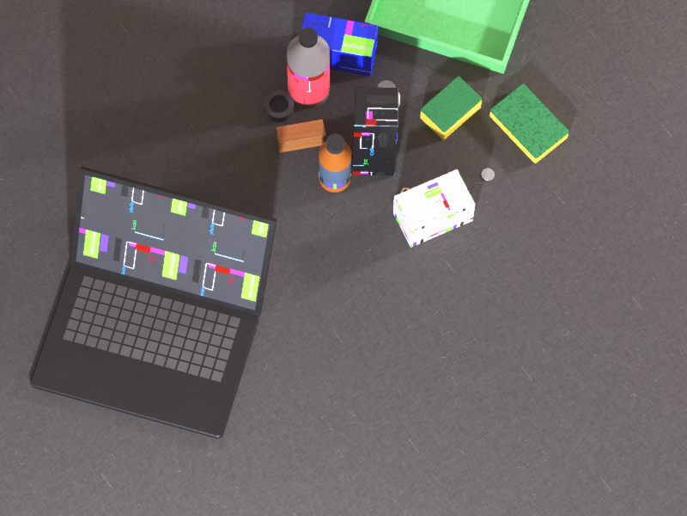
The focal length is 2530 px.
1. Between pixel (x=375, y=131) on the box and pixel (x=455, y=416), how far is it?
around 1.5 feet
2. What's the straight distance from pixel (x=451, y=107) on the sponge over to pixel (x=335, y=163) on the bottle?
around 0.8 feet
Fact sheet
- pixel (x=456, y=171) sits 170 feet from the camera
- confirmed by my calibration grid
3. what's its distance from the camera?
I think there's been a mix-up: it looks like 13.4 feet, not 170 feet.
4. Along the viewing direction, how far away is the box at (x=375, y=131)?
around 13.1 feet
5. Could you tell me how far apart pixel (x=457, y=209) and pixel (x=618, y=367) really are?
around 1.2 feet
